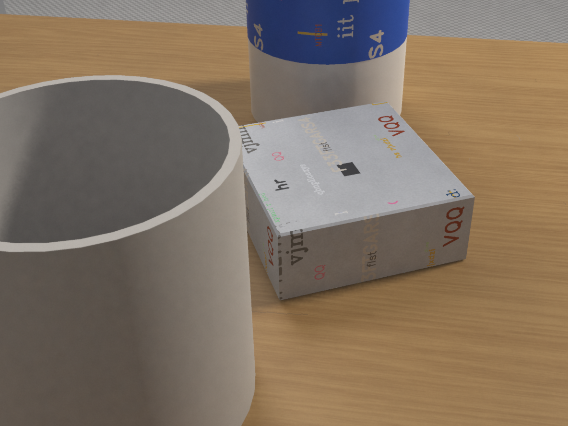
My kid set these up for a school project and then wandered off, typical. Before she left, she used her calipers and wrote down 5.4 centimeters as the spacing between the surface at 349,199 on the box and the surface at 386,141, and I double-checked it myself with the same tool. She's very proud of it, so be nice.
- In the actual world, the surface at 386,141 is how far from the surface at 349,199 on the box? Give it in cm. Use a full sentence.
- In the real scene, the surface at 349,199 on the box and the surface at 386,141 are separated by 5.4 cm, point to point.
